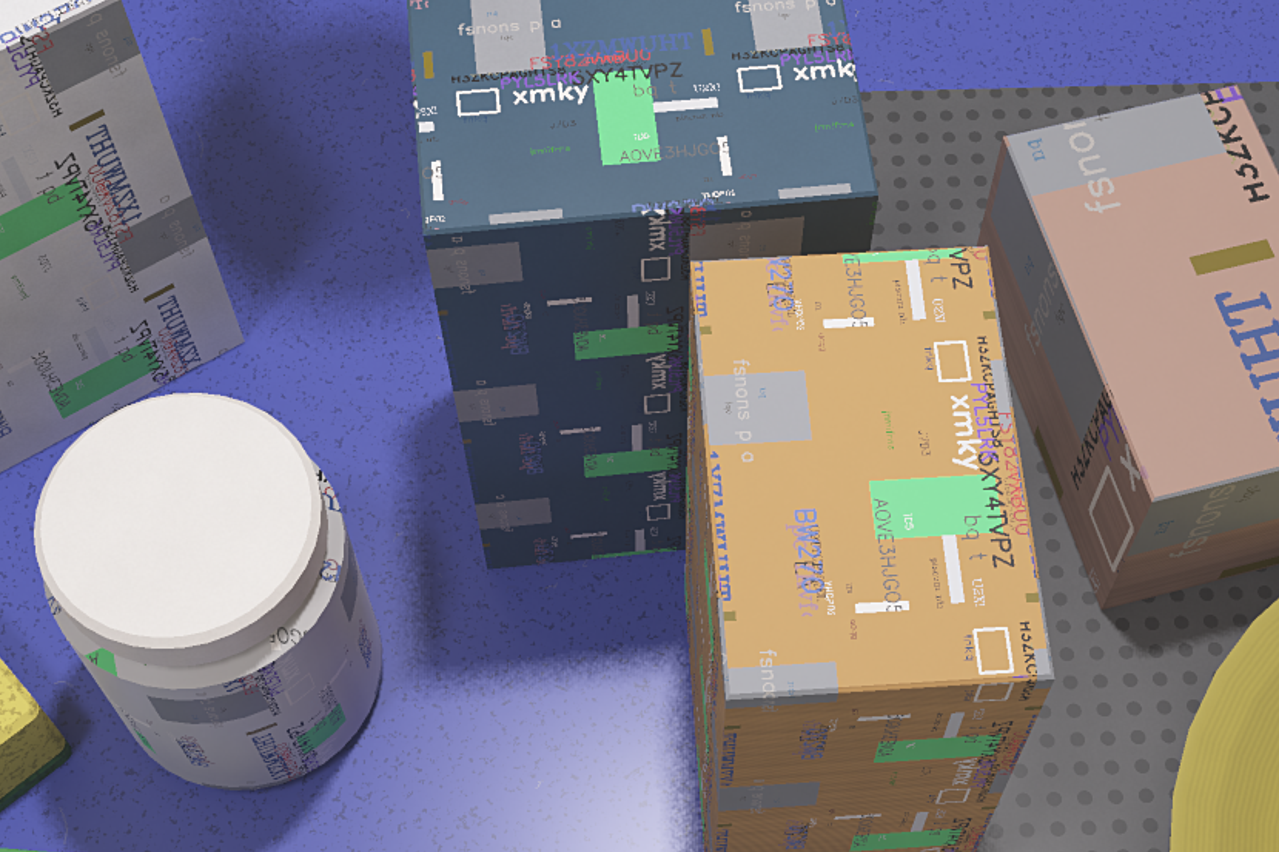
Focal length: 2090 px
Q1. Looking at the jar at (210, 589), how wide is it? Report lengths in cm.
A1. about 7 centimetres

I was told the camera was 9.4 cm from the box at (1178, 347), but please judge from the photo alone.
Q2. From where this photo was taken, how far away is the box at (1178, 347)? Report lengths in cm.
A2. about 54.8 centimetres

